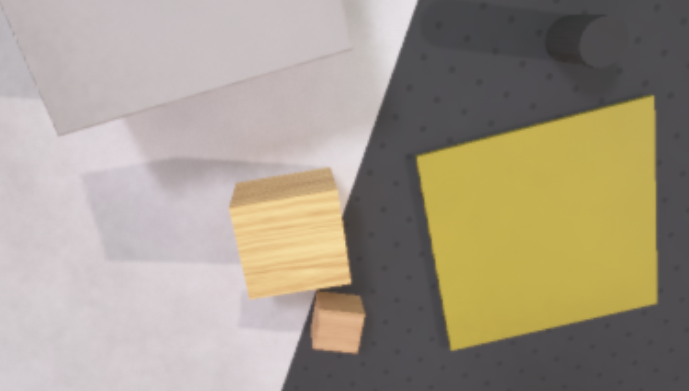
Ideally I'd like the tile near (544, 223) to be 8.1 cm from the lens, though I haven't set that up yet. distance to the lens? Relative to the camera, the tile near (544, 223) sits at a depth of 26.5 cm.
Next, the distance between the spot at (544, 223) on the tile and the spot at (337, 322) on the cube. The vector from the spot at (544, 223) on the tile to the spot at (337, 322) on the cube has a length of 10.2 cm.
